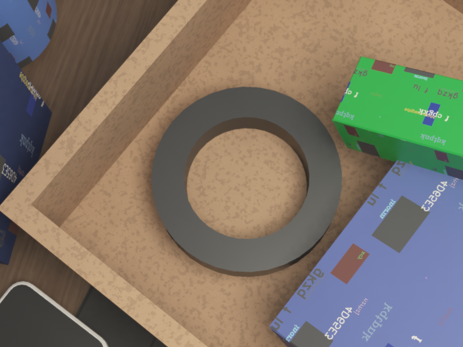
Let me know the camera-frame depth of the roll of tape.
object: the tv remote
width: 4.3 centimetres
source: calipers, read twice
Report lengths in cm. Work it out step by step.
Real span ≈ 11.5 cm
Edge pixels: (163, 223), (331, 139)
Span in pixels = √((331 − 163)² + (223 − 139)²) = 188 px
Focal length ≈ 880 px
Distance from the camera = focal length × real span / span in pixels = 880 × 11.5 / 188 = 53.8 cm
